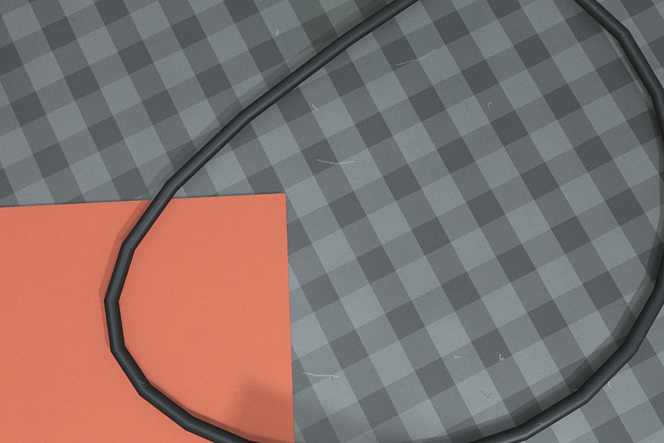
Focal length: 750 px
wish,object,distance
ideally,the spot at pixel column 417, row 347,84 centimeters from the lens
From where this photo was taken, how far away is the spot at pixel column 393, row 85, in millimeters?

258

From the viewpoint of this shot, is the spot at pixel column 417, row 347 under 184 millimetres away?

no

